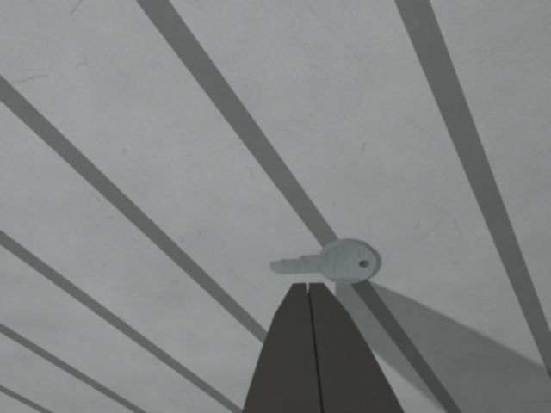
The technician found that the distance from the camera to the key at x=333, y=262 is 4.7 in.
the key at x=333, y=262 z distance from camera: 4.7 in
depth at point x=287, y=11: 3.1 in
